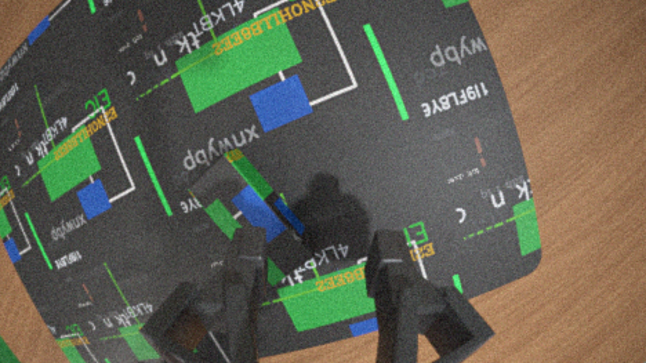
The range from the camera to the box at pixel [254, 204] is 17 cm.
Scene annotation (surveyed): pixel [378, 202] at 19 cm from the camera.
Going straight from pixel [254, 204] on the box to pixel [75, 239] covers 17 cm.
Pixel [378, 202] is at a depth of 19 cm.
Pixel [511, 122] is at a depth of 17 cm.
